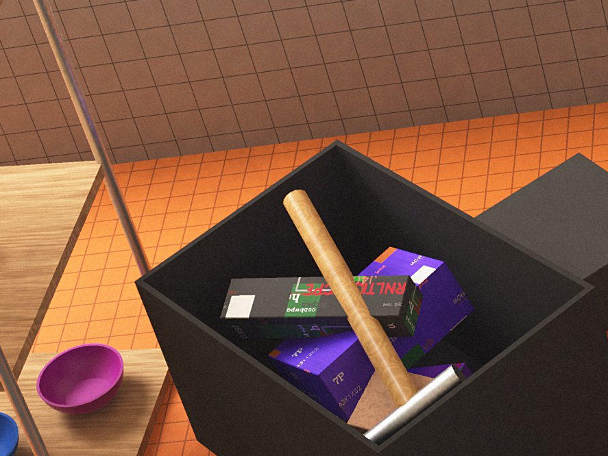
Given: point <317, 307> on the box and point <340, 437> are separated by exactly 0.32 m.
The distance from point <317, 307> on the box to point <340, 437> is 0.32 m.
